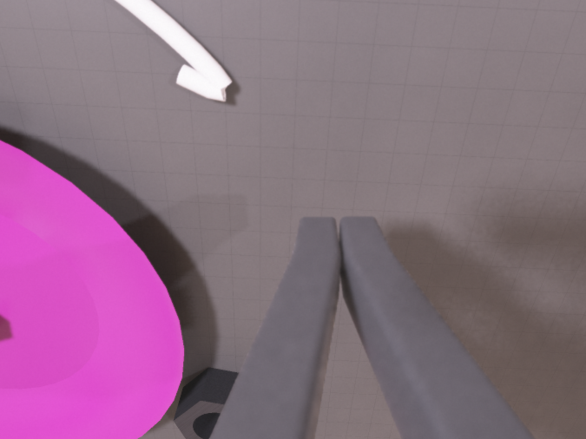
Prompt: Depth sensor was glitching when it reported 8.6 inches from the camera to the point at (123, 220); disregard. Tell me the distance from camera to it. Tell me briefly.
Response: 7.2 inches.

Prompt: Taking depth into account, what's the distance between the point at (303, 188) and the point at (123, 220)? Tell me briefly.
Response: I'd say 3 inches.

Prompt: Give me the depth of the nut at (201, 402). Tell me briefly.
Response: It's roughly 8.3 inches from the lens.

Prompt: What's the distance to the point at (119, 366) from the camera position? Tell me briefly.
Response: Around 8.4 inches.

